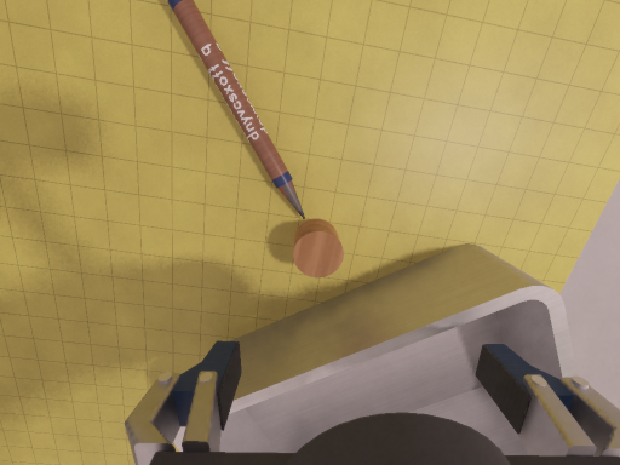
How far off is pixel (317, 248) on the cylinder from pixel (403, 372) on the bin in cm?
13.8 cm
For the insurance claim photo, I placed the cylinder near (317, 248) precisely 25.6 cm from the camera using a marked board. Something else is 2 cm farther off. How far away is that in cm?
27.6 cm
